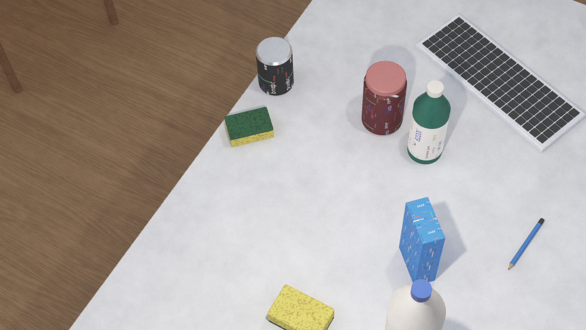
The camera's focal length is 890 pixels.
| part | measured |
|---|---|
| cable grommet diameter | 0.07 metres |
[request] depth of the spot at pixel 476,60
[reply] 1.87 metres
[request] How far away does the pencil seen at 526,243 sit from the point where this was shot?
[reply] 1.65 metres
